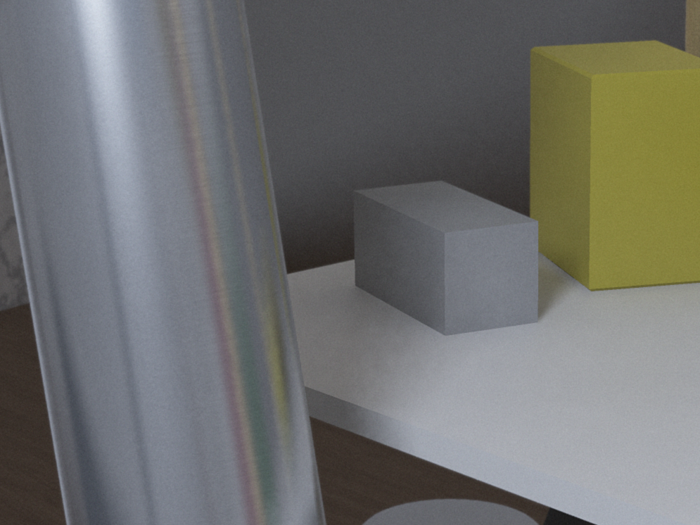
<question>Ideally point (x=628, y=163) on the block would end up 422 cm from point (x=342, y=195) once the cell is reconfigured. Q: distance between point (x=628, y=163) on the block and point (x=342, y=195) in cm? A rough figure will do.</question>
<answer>388</answer>
